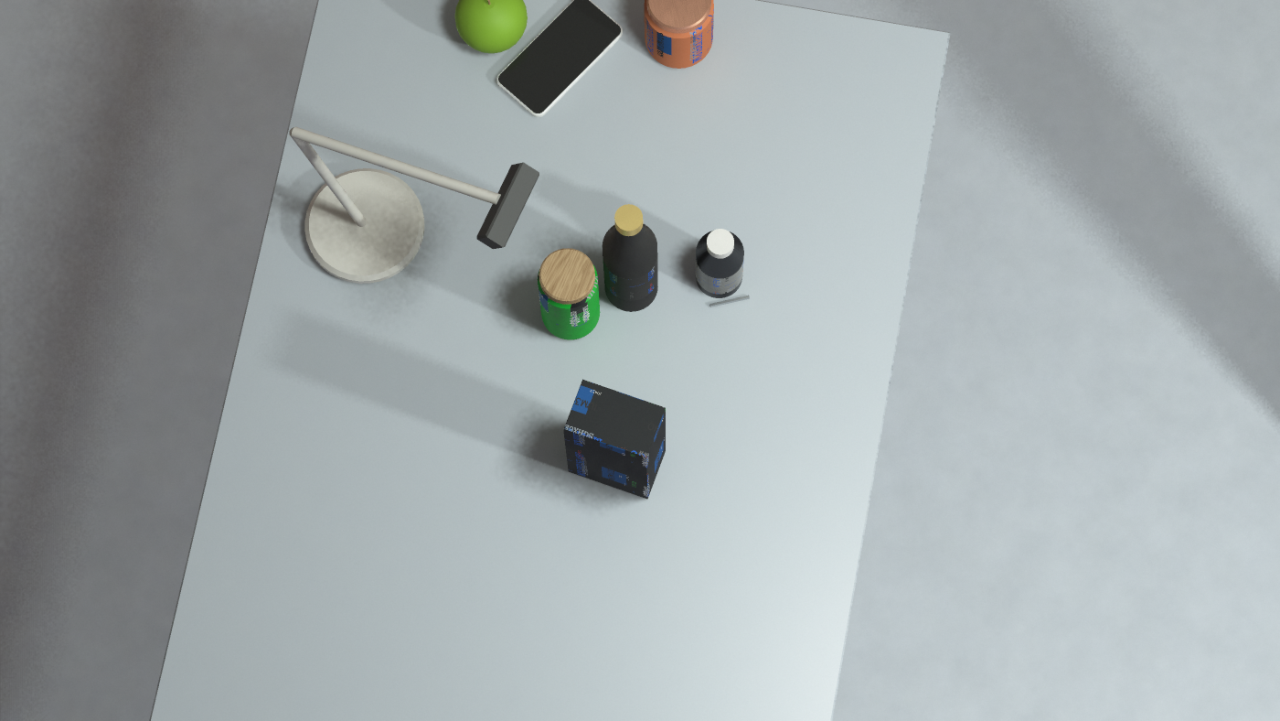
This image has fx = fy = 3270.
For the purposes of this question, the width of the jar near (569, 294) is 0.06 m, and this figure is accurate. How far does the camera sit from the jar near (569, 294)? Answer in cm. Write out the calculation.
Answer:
Real size = 6.0 cm, as given
Opposite edges: (539, 296), (598, 291)
Apparent size = √((598 − 539)² + (296 − 291)²) = 59 px
Depth = focal length × real size / apparent size = 3270 × 6.0 / 59 = 332.5 cm
